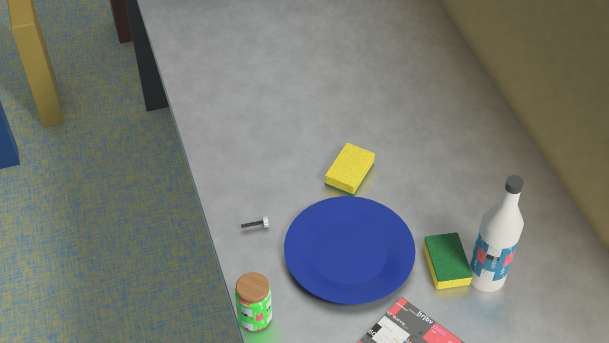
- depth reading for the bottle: 1.57 meters
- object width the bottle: 0.07 meters
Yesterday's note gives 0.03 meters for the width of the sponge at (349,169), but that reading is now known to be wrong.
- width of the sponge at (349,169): 0.08 meters
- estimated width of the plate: 0.27 meters
